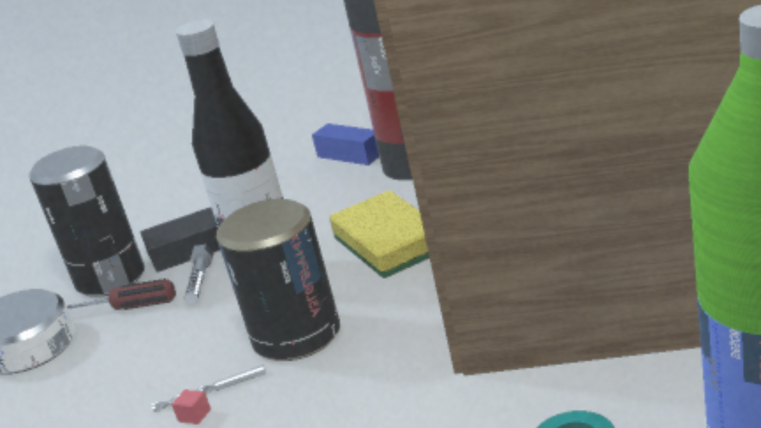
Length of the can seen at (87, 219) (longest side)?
It measures roughly 0.128 m.
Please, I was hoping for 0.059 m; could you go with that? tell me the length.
Looks like 0.128 m.
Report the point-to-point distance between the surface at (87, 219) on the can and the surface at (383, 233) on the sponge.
It's about 0.256 m.
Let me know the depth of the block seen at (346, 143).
The block seen at (346, 143) sits about 1.254 m away.
